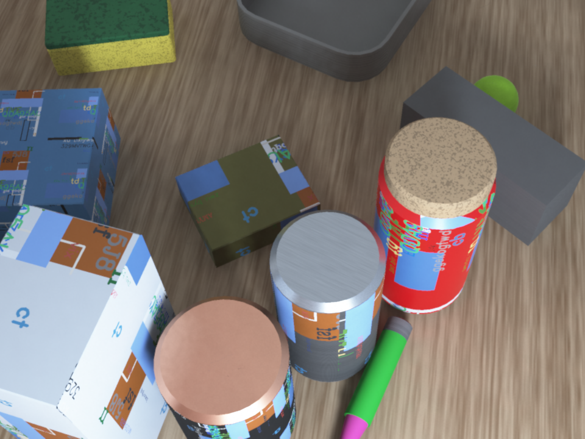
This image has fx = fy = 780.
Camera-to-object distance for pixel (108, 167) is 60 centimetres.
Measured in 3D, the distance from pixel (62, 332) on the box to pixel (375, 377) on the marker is 22 centimetres.
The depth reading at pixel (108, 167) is 60 centimetres.
